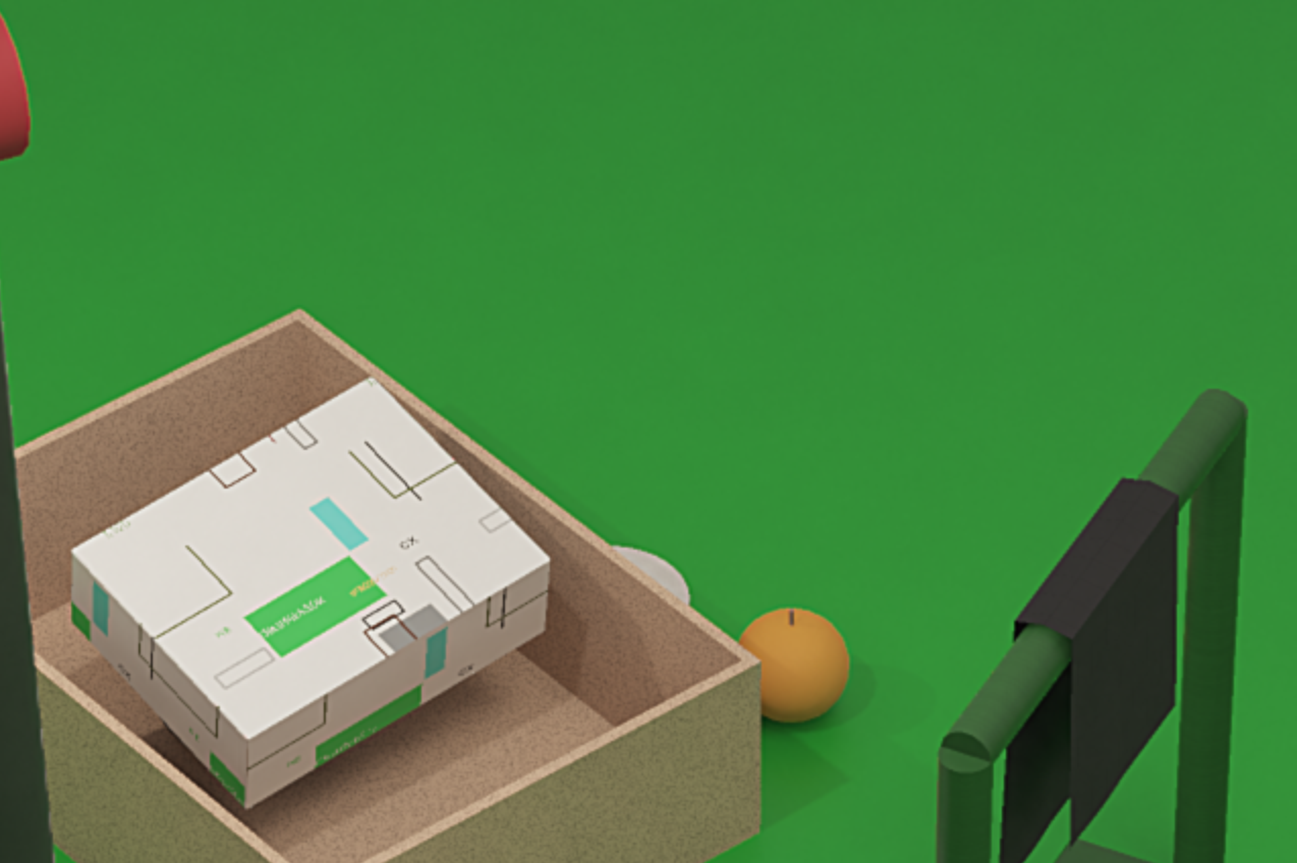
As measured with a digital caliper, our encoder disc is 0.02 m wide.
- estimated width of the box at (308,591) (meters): 0.21
